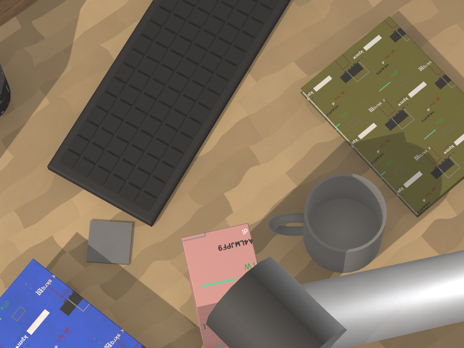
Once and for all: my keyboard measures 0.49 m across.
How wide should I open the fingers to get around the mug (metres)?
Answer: 0.09 m
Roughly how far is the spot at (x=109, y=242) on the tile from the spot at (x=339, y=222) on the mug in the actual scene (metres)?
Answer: 0.24 m
